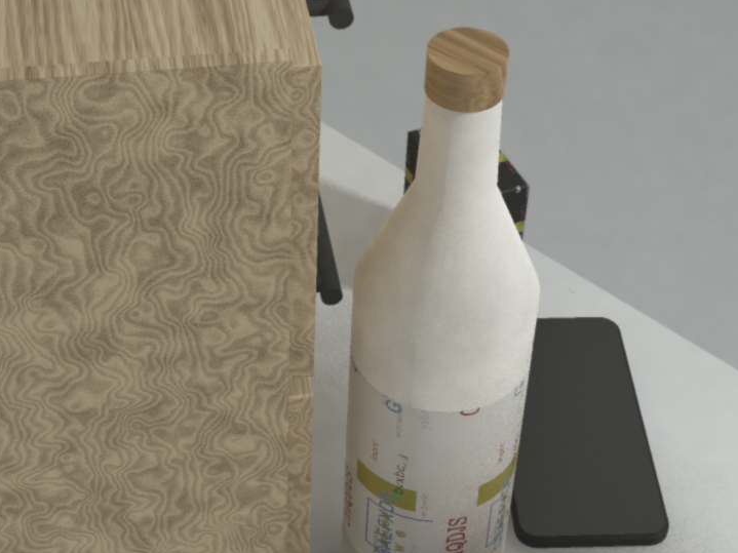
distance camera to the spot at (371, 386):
73cm
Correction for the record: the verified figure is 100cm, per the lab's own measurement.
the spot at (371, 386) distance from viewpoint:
100cm
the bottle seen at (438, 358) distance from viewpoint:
96cm
